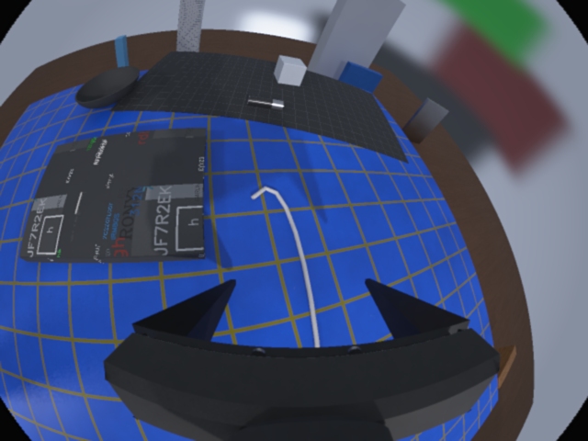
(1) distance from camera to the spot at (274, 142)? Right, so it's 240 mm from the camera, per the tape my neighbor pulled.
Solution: 240 mm
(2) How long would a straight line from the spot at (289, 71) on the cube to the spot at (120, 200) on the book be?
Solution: 316 mm
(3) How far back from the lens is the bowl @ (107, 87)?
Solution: 198 mm
